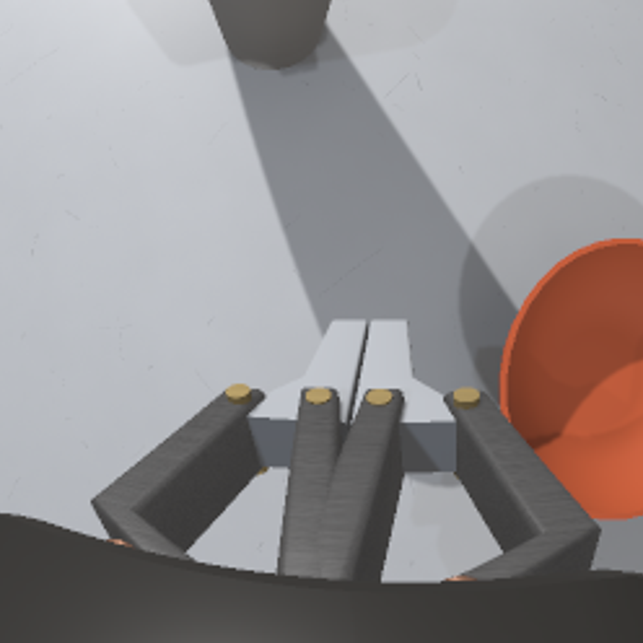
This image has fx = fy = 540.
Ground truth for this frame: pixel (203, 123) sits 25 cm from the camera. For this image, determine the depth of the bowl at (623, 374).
around 24 cm
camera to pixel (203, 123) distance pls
25 cm
